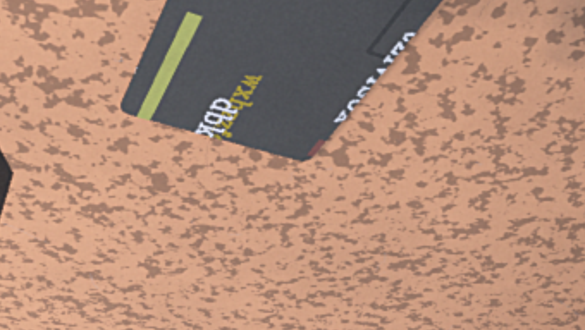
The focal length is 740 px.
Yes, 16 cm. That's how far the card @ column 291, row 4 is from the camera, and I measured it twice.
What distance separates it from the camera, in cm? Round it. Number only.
16

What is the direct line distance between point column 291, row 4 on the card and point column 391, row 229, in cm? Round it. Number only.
10

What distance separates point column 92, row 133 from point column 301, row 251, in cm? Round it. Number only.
9

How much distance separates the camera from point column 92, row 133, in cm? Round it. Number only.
20

